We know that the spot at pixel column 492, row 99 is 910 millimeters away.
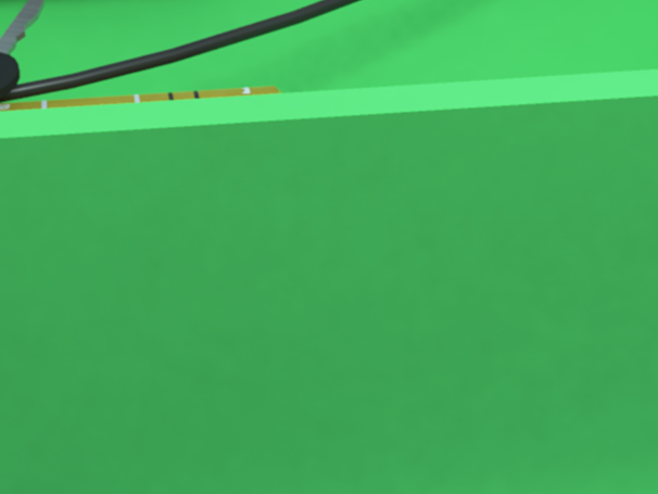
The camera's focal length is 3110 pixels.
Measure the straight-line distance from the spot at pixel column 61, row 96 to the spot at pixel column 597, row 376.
290 millimeters
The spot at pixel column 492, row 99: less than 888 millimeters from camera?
No
